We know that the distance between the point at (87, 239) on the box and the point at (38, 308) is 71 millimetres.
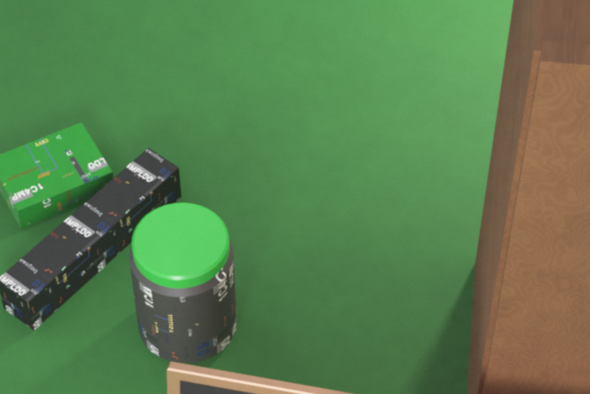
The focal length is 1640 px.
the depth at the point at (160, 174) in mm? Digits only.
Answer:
1421
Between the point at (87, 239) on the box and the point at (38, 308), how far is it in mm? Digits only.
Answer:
71
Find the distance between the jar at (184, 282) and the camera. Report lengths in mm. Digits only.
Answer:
1262
